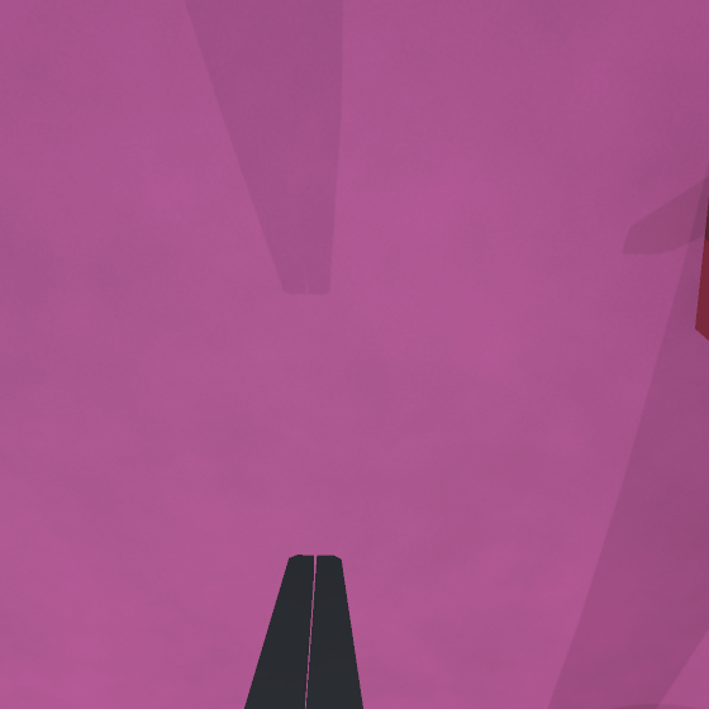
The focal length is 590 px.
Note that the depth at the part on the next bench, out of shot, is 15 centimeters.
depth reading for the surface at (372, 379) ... 17.8 centimeters
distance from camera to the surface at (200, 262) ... 15.9 centimeters
